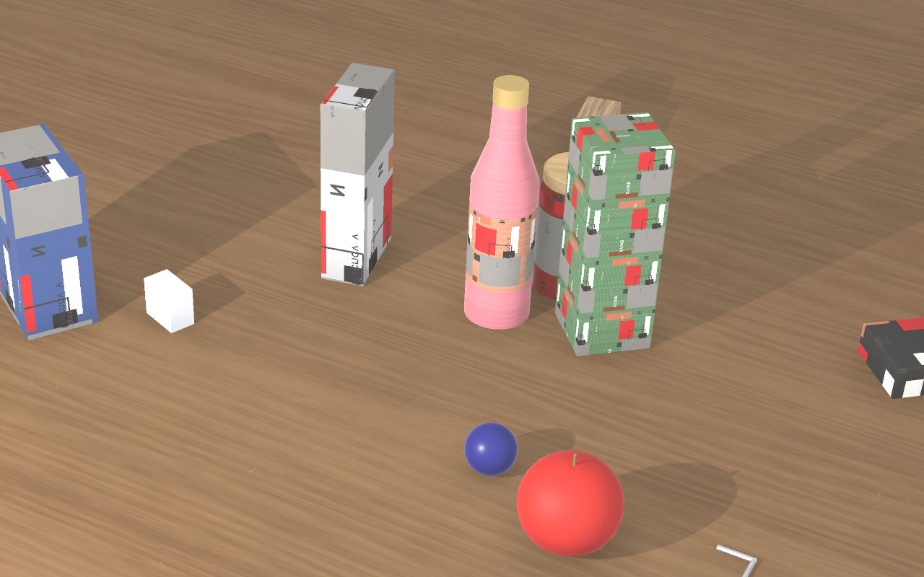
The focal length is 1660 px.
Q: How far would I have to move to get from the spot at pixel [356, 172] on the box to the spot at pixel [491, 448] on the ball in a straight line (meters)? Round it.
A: 0.3 metres.
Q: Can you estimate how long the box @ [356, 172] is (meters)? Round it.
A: 0.2 metres.
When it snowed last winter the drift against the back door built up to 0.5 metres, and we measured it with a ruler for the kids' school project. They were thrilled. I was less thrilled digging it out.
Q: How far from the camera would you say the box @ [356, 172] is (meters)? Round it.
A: 1.5 metres.
